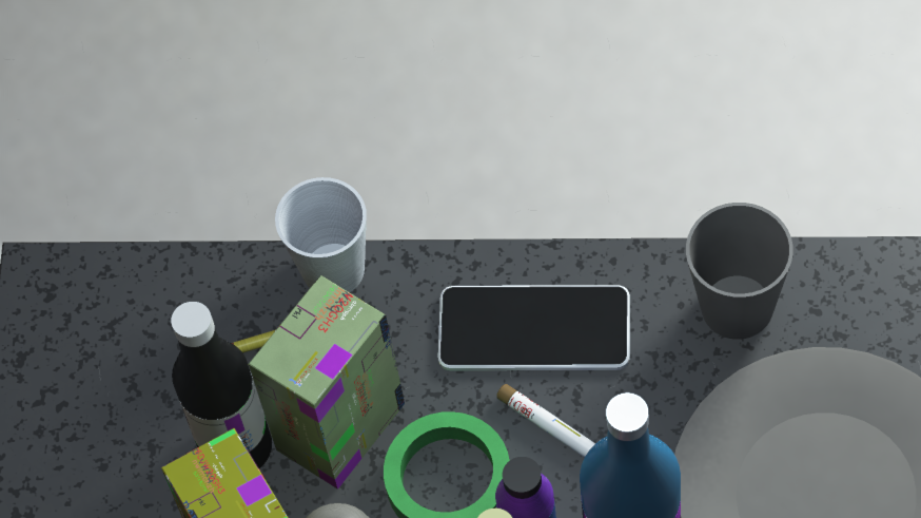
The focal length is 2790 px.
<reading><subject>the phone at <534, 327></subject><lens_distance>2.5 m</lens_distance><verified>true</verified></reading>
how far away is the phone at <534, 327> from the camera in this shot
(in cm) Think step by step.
Depth = 250.0 cm (given)
There's nothing to calculate: the depth is 250.0 cm.
